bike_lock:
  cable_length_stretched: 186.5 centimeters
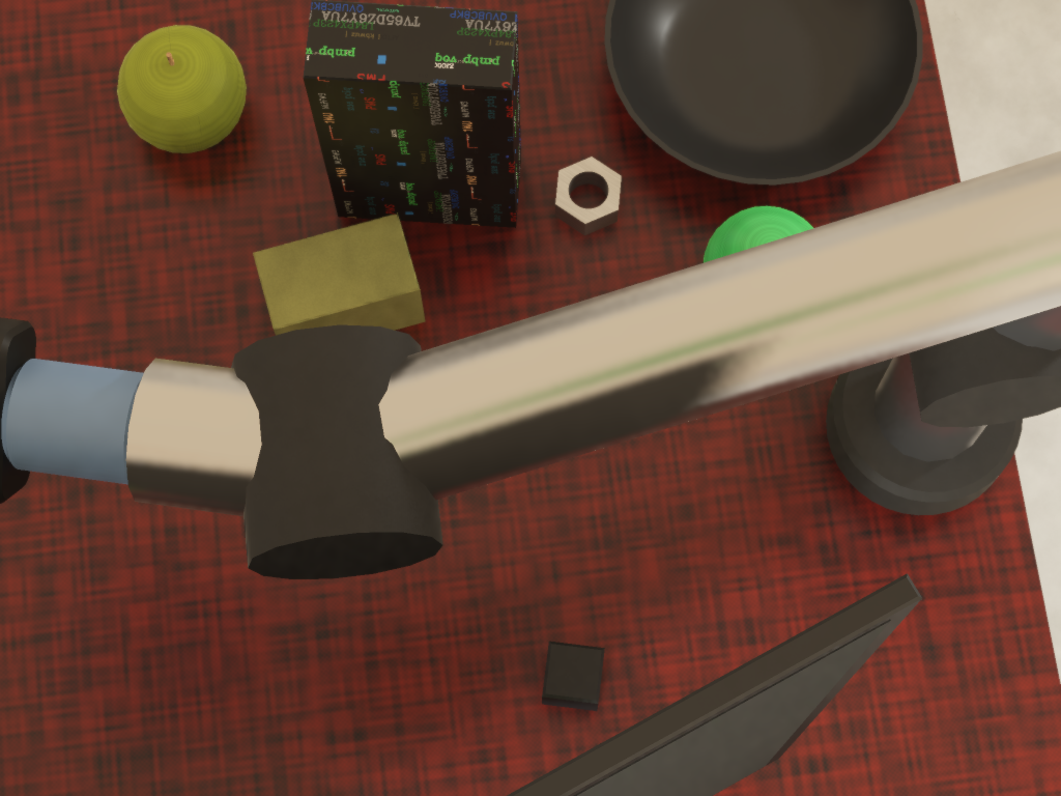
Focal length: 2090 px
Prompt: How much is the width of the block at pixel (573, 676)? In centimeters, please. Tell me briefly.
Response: In reality, the block at pixel (573, 676) is 2.6 centimeters wide.

